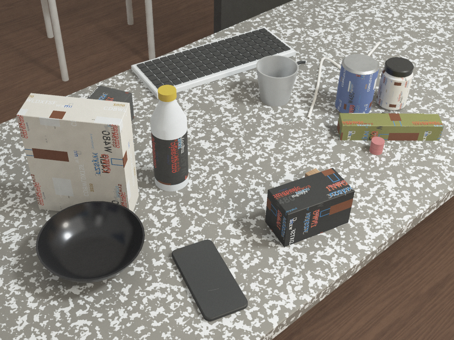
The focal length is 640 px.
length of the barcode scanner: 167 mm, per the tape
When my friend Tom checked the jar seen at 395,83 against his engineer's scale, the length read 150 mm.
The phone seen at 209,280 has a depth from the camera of 1352 mm.
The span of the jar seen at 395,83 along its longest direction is 150 mm.
